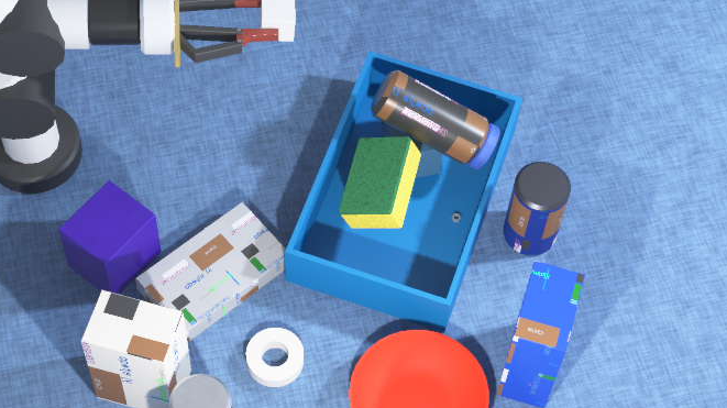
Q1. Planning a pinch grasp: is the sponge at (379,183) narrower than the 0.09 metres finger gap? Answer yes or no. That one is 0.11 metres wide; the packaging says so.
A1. no

